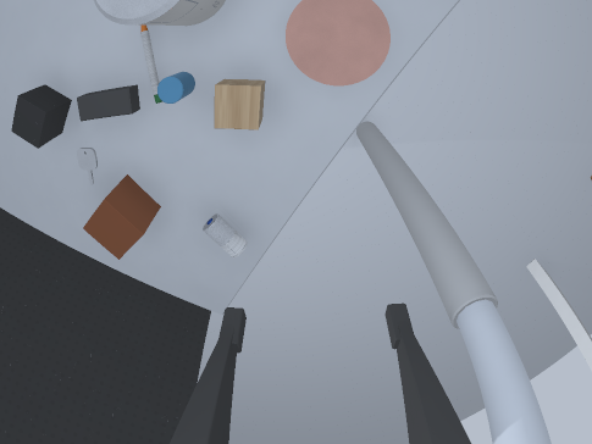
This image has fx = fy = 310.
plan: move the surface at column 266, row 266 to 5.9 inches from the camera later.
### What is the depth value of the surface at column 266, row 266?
65 inches, roughly.

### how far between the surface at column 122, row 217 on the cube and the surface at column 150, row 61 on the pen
Straight line: 6.2 inches.

